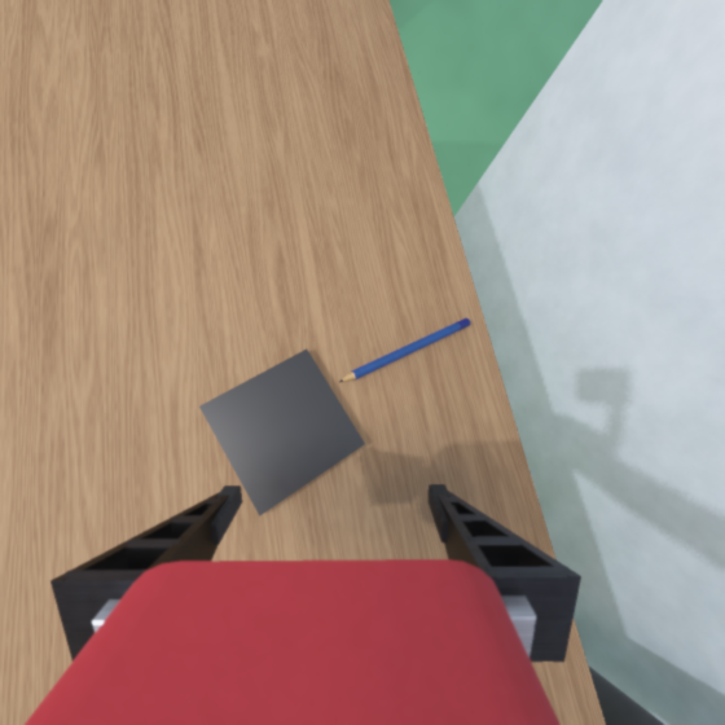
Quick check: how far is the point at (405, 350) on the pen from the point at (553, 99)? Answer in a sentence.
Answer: I'd say 23.6 inches.
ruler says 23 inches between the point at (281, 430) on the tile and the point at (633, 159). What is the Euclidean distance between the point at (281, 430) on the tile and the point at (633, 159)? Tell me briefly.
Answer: 23 inches
